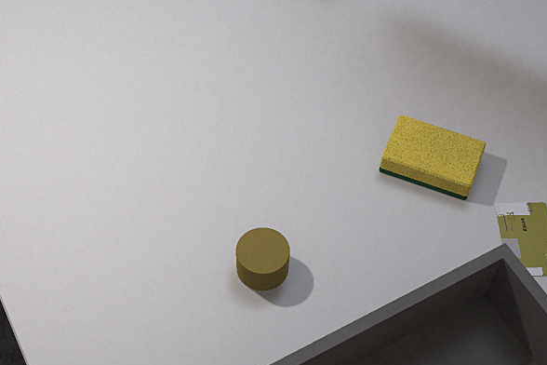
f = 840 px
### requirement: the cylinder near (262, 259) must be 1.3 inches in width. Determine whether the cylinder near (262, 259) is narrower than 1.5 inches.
Nope

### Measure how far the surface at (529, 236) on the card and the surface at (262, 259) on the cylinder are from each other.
Around 10.9 inches

